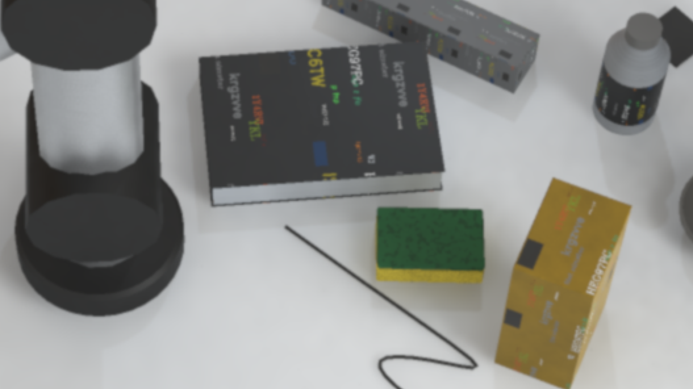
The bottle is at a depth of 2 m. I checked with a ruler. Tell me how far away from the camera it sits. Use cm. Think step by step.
Depth = 200.0 cm (as stated)
So the depth is 200.0 cm.
